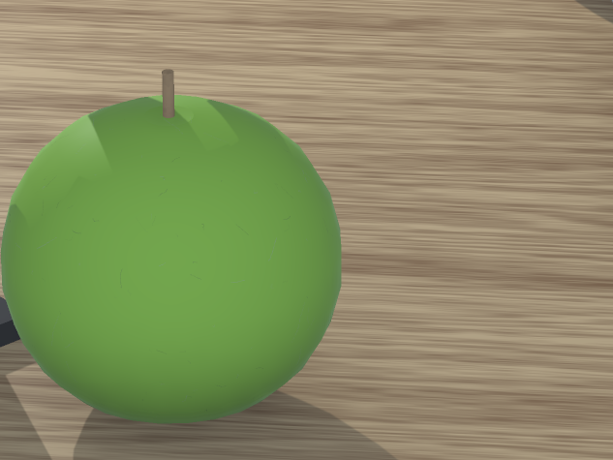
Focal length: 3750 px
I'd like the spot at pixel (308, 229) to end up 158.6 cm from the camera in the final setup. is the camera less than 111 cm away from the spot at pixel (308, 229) yes
